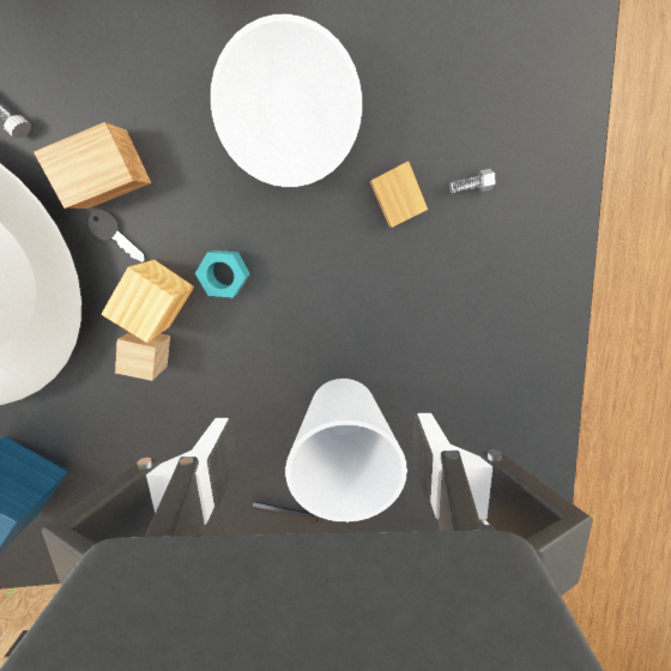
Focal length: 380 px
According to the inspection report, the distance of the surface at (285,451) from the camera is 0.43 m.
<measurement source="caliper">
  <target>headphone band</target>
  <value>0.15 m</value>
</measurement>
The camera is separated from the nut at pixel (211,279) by 0.36 m.
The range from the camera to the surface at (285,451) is 0.43 m.
